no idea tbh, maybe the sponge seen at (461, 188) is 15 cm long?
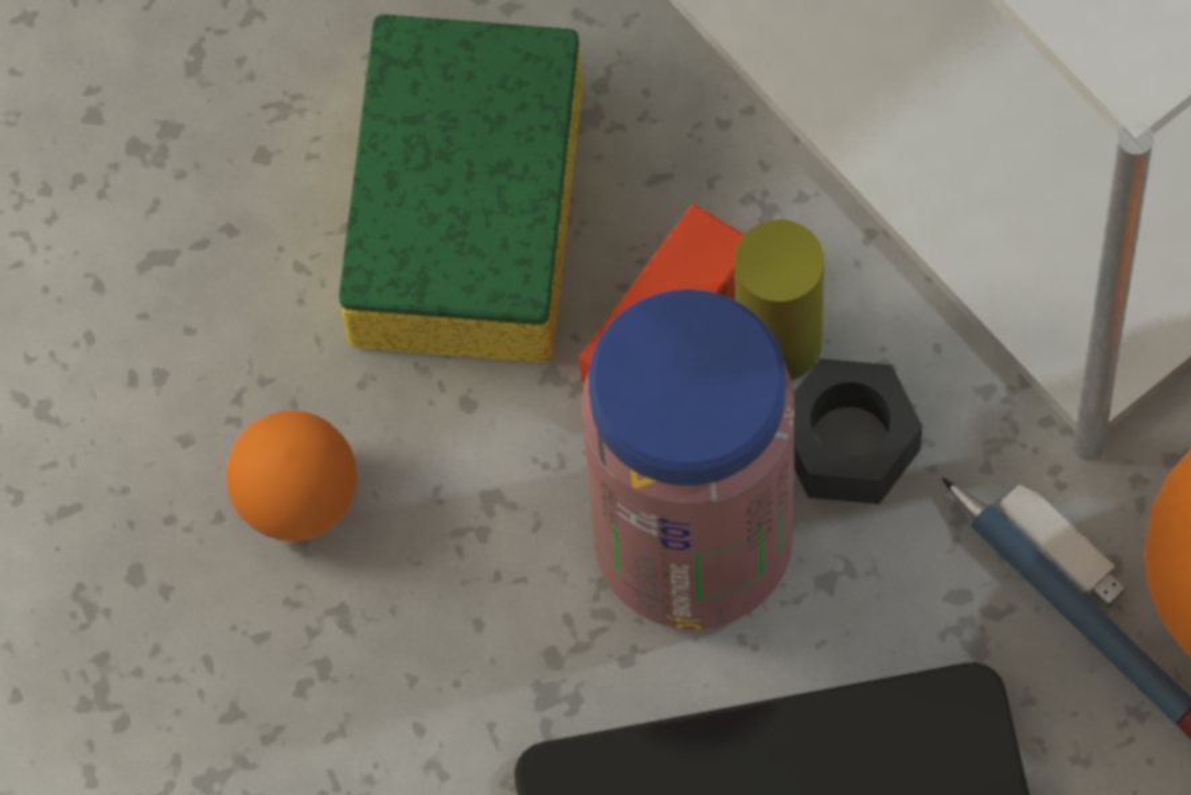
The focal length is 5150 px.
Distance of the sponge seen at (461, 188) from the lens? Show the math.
Actual size ≈ 10.5 cm
Edge pixels: (442, 354), (479, 21)
Size in the image = sqrt((479 - 442)^2 + (354 - 21)^2) = 335 px
Depth = focal length * actual size / size in the image = 5150 * 10.5 / 335 = 161.4 cm
